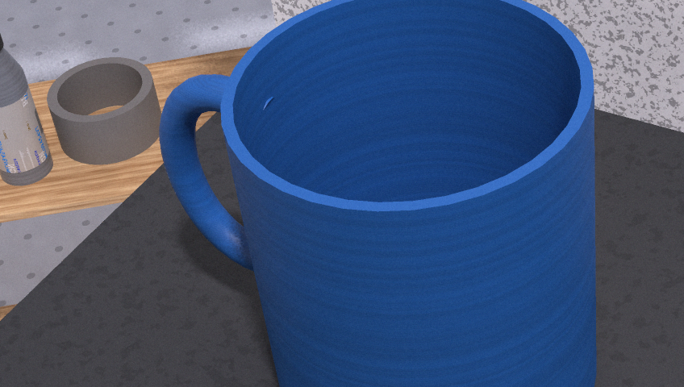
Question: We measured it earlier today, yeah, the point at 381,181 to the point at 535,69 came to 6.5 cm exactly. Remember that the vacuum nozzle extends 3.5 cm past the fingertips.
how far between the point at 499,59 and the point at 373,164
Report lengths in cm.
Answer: 5.3 cm

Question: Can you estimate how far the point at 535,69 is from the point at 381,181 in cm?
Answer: 6.5 cm

